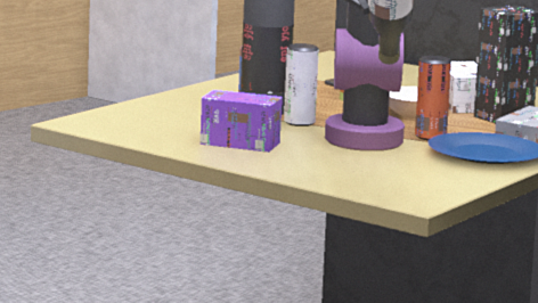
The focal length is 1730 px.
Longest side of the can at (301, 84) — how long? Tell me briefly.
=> Roughly 0.5 ft.
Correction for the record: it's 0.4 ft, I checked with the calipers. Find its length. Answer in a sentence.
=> It's 0.4 ft.
